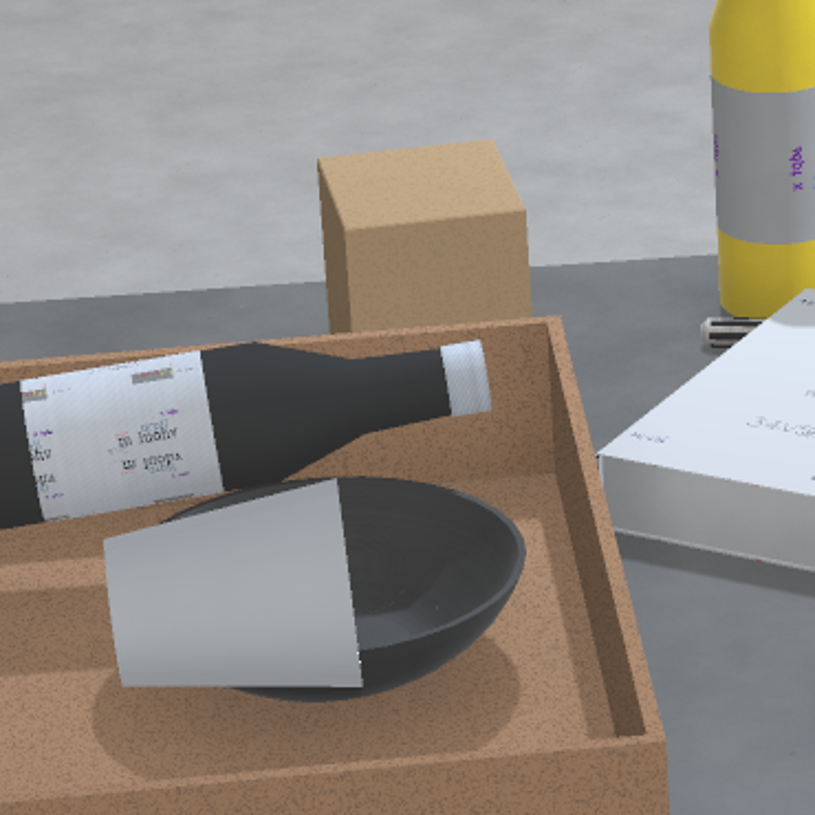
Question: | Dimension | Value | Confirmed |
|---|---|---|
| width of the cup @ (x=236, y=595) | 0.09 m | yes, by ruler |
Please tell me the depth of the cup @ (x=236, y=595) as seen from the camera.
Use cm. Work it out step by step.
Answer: Real size = 9.0 cm, as given
Edges: (110, 612), (348, 582)
Size in pixels = √((348 - 110)² + (612 - 582)²) = 240 px
Focal length ≈ 5340 px
Depth = focal length · real size / size in pixels = 5340 · 9.0 / 240 = 200.2 cm
